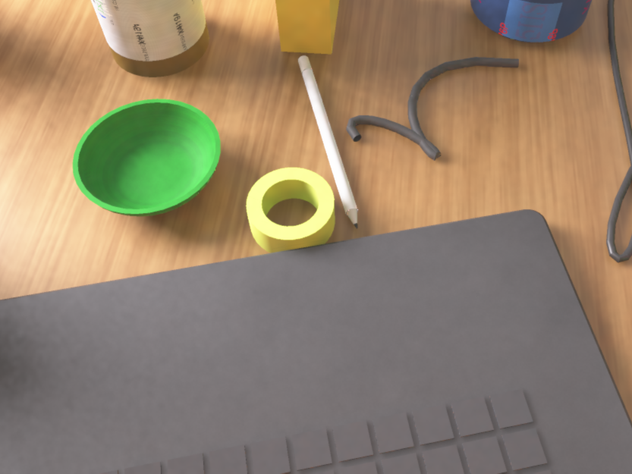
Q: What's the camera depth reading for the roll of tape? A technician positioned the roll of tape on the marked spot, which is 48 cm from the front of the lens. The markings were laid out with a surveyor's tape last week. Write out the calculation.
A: Depth ≈ 48.0 cm (your figure)
There's nothing to calculate: the depth is 48.0 cm.
